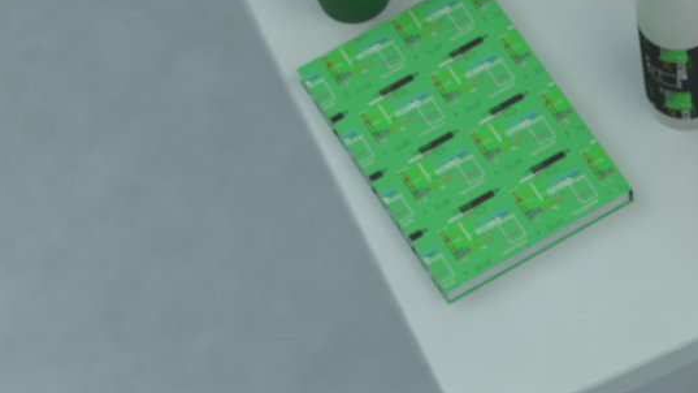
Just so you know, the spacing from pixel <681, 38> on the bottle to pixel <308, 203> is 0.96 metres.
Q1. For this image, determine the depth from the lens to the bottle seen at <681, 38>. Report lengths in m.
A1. Approximately 2.27 metres.

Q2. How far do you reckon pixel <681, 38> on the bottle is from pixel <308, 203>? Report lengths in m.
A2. 0.96 metres.

